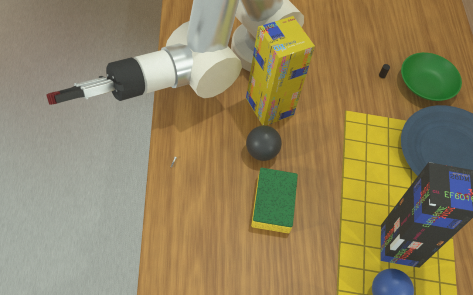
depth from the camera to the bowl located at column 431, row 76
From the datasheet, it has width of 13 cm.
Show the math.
Actual span ≈ 13.0 cm, as given
Edges: (403, 63), (459, 91)
Span in pixels = sqrt((459 - 403)^2 + (91 - 63)^2) = 63 px
Focal length ≈ 560 px
Distance = focal length * actual span / span in pixels = 560 * 13.0 / 63 = 115.6 cm
